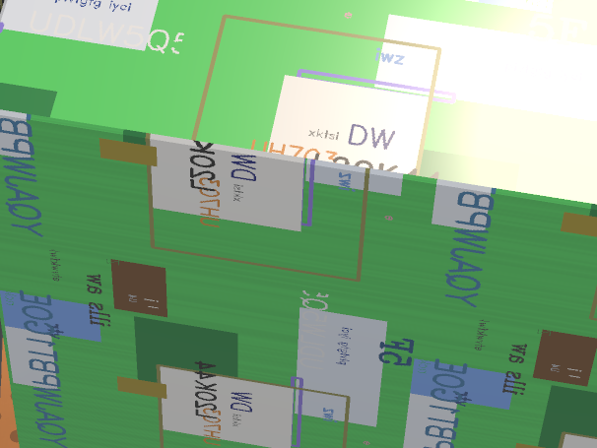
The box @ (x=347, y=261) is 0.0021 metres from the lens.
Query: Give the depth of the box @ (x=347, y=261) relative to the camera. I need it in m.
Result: That 0.0021 metres doesn't fit this picture. I'd estimate 0.51 metres.
